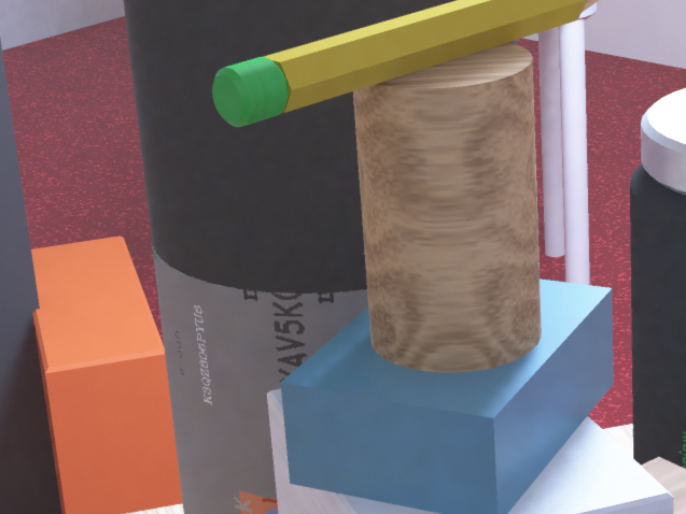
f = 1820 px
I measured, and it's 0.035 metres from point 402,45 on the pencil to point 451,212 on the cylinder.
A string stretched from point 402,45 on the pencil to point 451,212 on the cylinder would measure 0.035 metres.
